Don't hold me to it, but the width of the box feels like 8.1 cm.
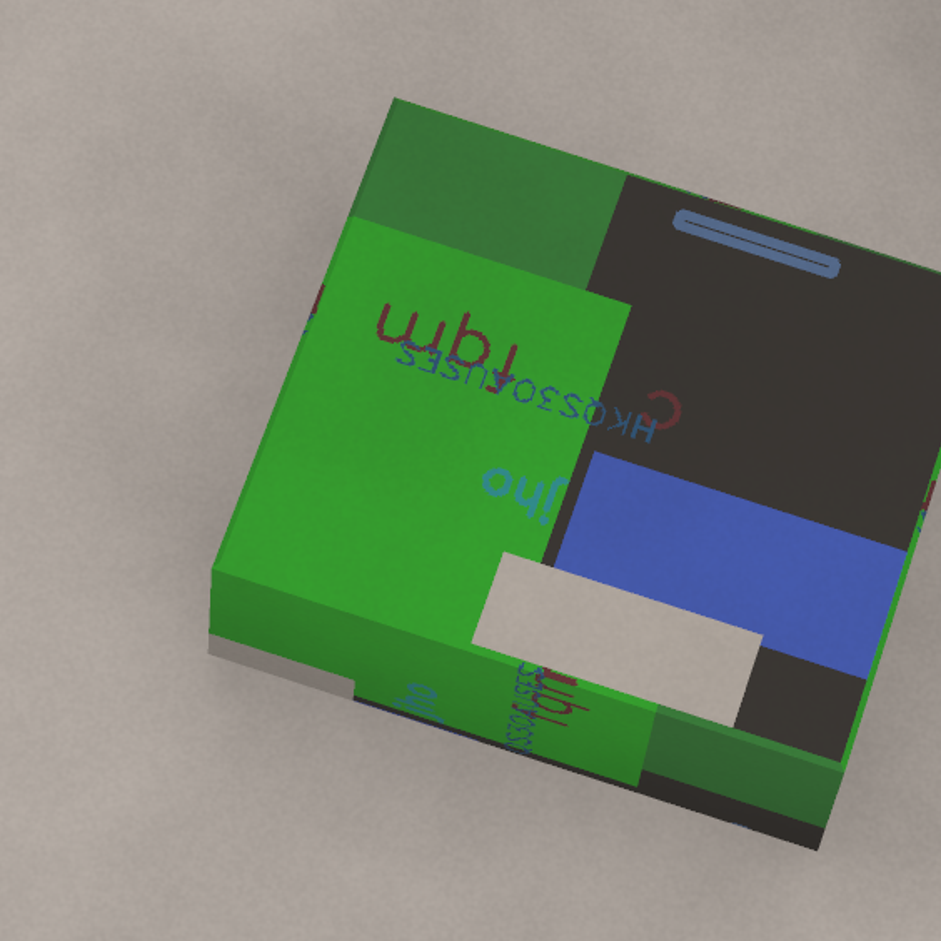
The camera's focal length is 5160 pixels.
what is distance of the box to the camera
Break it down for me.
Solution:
True span ≈ 7.9 cm
Opposite edges: (289, 371), (907, 570)
Apparent span = √((907 − 289)² + (570 − 371)²) = 649 px
Distance from the camera = focal length × true span ÷ apparent span = 5160 × 7.9 ÷ 649 = 62.8 cm
